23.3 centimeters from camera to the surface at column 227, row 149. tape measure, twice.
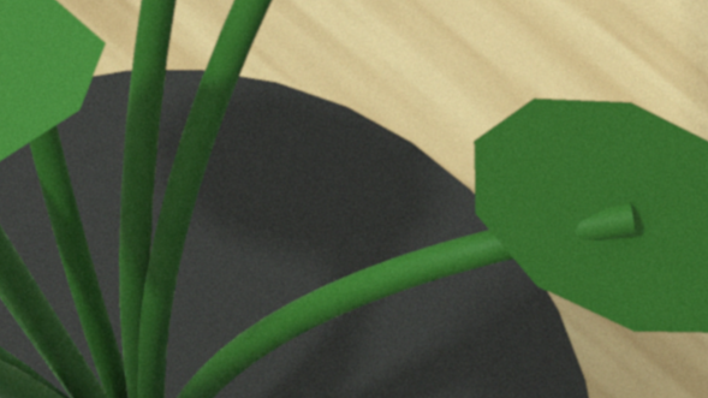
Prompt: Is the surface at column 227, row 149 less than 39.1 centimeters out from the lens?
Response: Yes

